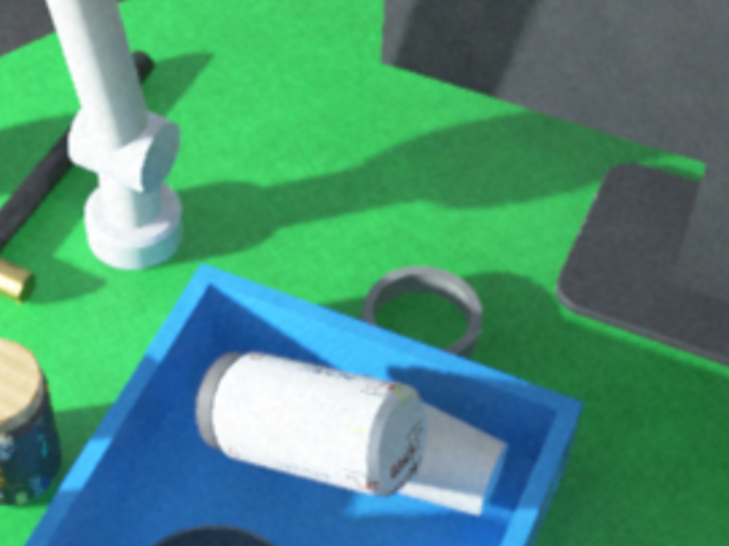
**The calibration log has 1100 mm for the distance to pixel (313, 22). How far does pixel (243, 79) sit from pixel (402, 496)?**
Around 333 mm.

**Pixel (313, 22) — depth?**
1100 mm.

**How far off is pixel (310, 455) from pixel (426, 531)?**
Around 107 mm.

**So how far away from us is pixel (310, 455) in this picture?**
Around 779 mm.

